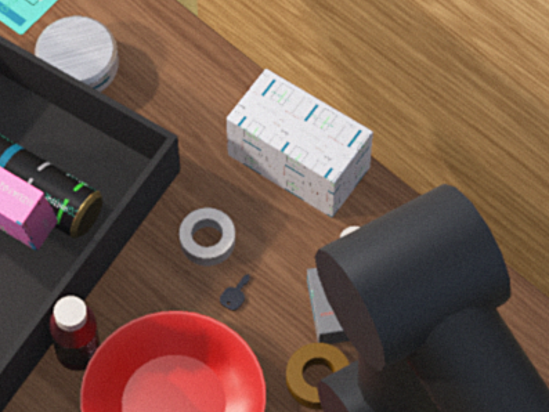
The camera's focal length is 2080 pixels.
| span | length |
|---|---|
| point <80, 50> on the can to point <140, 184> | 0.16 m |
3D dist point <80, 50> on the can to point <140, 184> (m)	0.16
